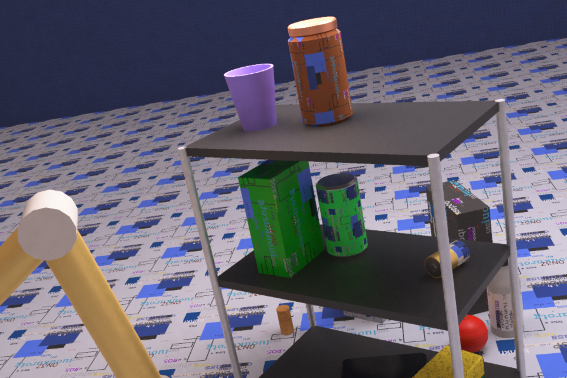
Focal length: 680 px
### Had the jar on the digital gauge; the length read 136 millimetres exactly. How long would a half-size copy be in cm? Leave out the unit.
6.8

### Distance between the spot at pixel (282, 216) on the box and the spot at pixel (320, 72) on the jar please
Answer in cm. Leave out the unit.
20.2

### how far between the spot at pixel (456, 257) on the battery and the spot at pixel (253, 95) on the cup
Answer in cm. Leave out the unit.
34.1

